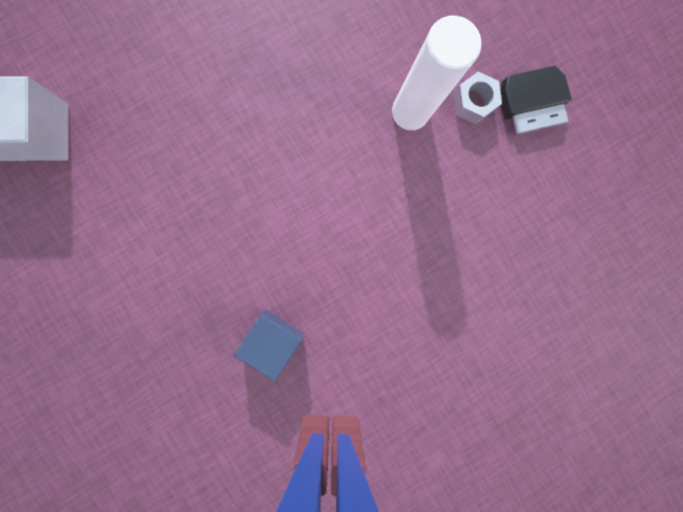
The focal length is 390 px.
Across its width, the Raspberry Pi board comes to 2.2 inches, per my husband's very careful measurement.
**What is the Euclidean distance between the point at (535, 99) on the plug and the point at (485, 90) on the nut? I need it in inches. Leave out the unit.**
1

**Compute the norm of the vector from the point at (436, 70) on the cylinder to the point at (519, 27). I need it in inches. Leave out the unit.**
3.9

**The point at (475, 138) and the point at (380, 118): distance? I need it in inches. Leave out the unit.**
1.9

